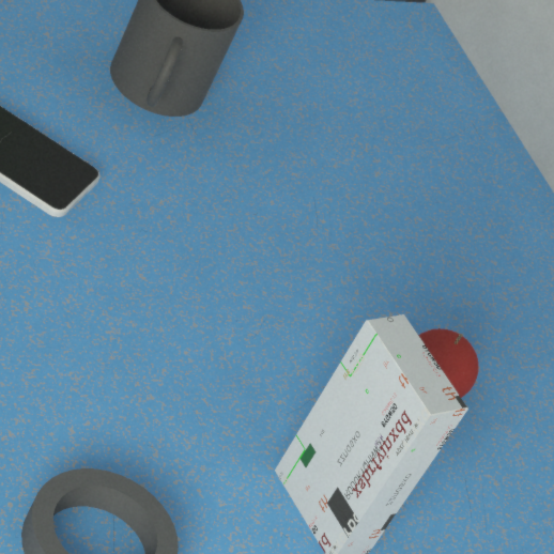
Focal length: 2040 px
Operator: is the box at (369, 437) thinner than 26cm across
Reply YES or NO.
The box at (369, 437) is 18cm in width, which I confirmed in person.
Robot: YES
